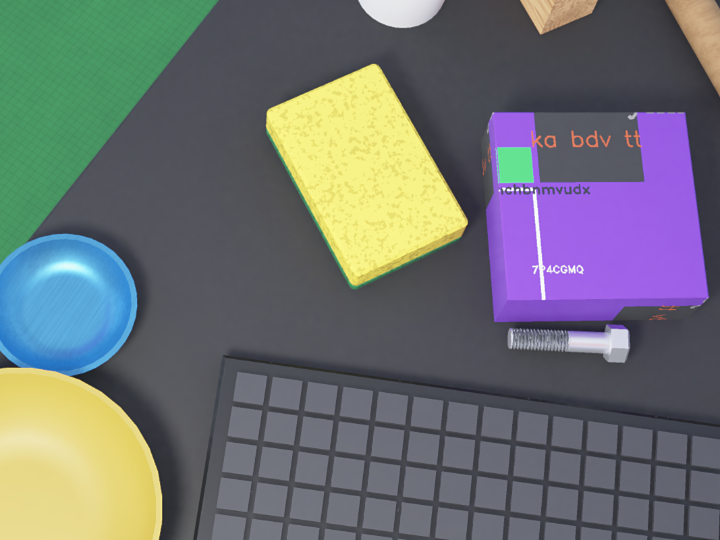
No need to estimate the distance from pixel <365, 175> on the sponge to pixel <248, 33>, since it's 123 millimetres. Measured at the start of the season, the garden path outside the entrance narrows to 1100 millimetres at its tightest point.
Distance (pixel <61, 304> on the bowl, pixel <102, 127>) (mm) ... 915
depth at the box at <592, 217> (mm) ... 760
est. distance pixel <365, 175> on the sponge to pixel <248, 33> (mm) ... 123
